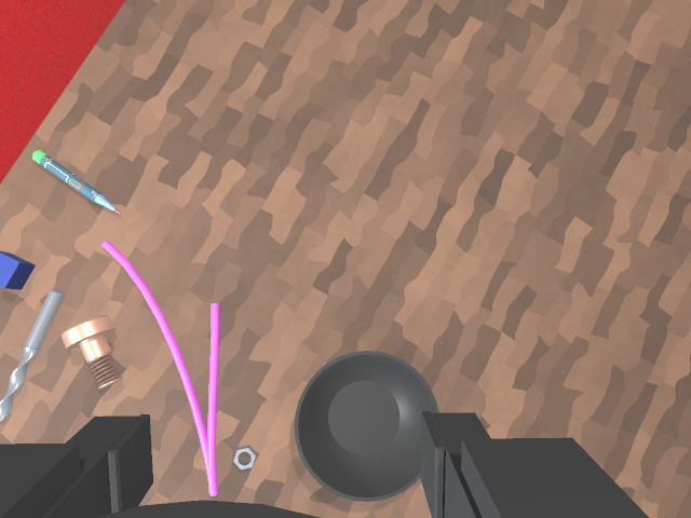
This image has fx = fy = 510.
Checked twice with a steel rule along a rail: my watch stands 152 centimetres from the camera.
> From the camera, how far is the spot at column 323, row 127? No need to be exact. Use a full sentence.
Seen from the camera, the spot at column 323, row 127 lies at a depth of 46 centimetres.
